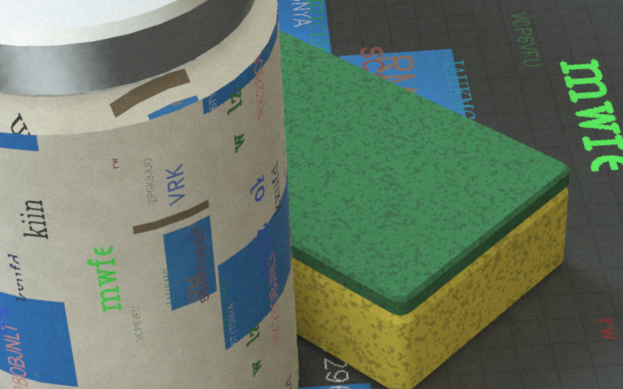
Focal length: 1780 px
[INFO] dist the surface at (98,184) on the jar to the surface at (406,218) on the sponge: 0.117 m
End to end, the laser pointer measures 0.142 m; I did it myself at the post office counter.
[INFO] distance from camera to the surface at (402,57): 0.554 m
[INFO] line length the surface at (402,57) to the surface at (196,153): 0.214 m
